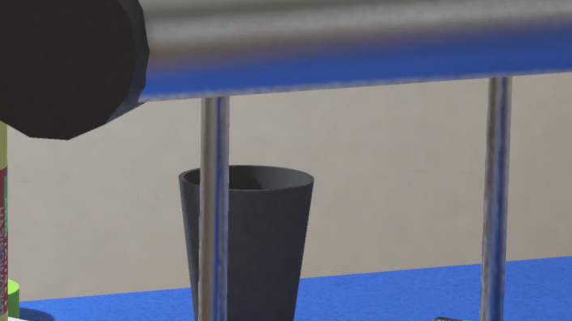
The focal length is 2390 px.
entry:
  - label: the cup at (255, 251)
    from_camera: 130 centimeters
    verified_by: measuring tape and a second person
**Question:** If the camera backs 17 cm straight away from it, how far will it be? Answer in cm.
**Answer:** 147 cm

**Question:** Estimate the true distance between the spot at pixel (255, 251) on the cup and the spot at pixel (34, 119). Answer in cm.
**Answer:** 55.3 cm

